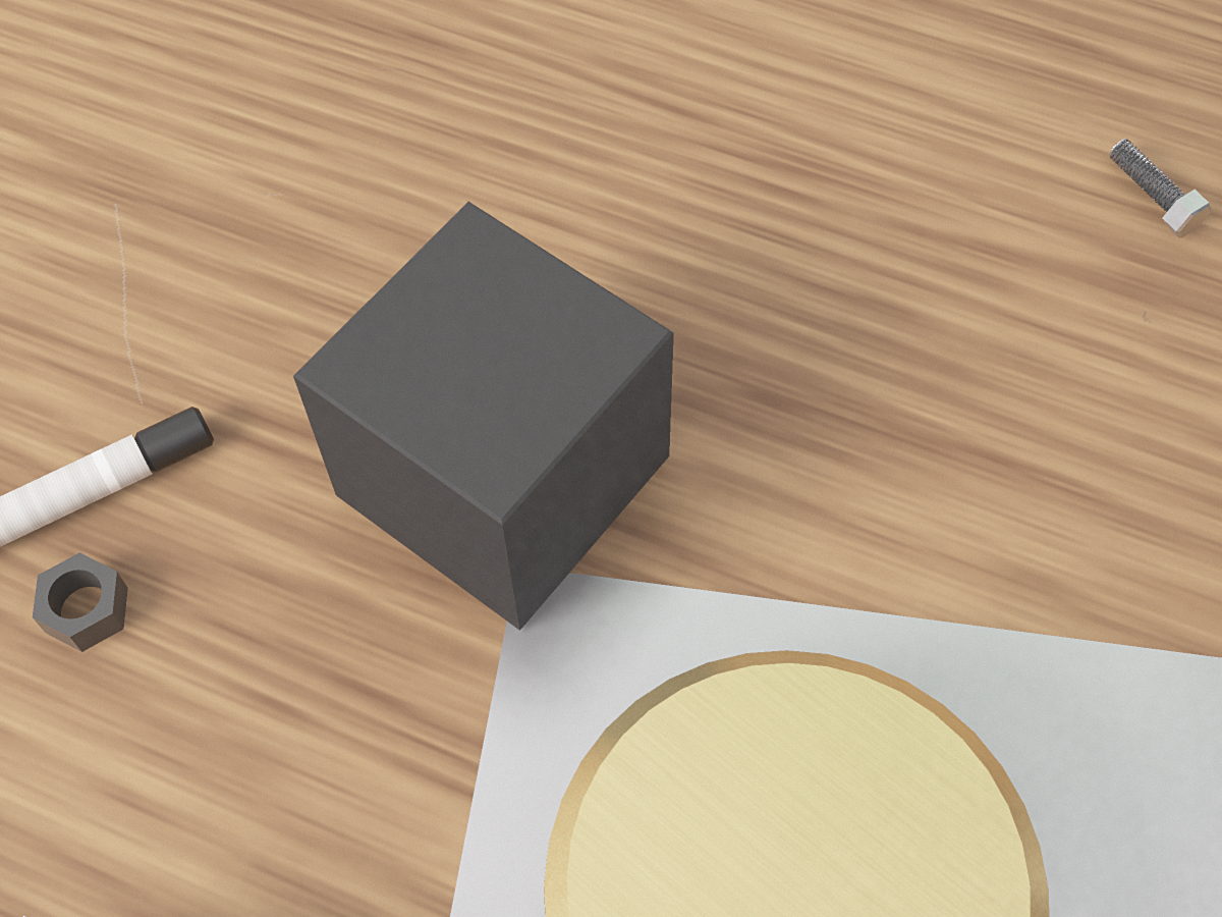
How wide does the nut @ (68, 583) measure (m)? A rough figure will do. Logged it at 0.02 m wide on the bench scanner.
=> 0.02 m
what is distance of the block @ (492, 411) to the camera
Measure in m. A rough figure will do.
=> 0.33 m
